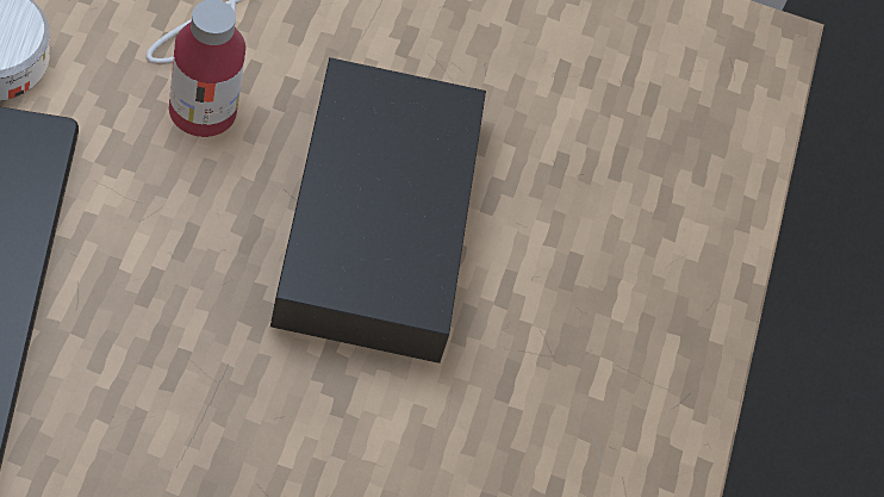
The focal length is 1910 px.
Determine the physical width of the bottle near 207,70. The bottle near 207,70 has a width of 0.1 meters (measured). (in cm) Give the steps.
Real span ≈ 10.0 cm (as stated)
So the width is 10.0 cm.
